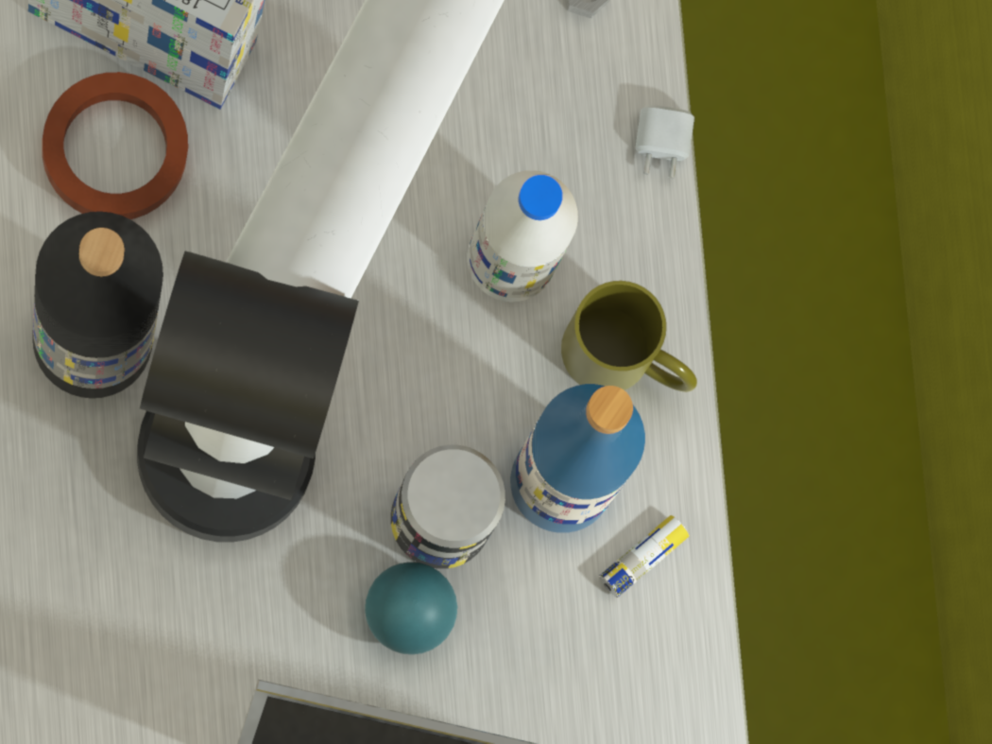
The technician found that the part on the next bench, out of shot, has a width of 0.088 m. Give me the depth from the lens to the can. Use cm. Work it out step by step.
Actual span ≈ 7.3 cm
Edge pixels: (401, 483), (493, 529)
Span in the image = √((493 - 401)² + (529 - 483)²) = 103 px
Focal length ≈ 5080 px
Distance from the camera = focal length · actual span / span in the image = 5080 · 7.3 / 103 = 360.0 cm
